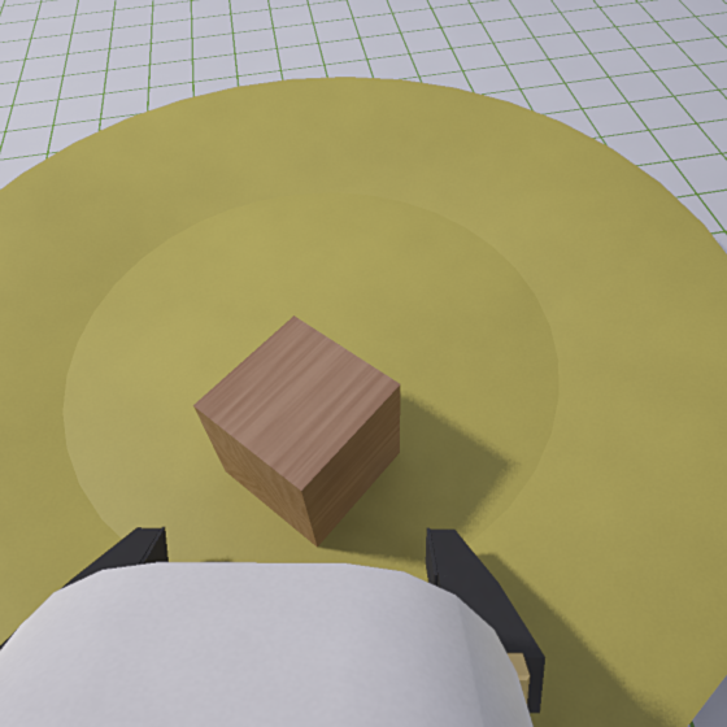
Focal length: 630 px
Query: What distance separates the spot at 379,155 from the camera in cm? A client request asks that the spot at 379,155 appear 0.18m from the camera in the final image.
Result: 25
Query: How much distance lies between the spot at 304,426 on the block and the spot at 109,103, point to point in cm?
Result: 23
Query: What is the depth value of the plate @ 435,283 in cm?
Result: 21.5
